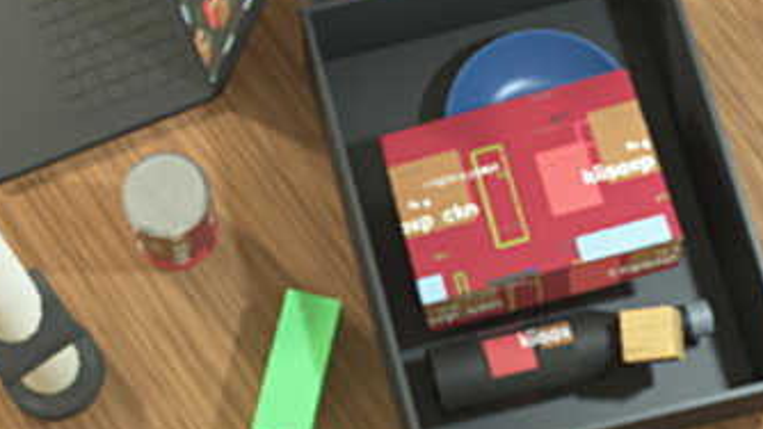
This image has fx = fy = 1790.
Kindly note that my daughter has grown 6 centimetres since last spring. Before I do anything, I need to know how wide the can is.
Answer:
Close to 7 centimetres.
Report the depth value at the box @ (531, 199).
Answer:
Around 143 centimetres.
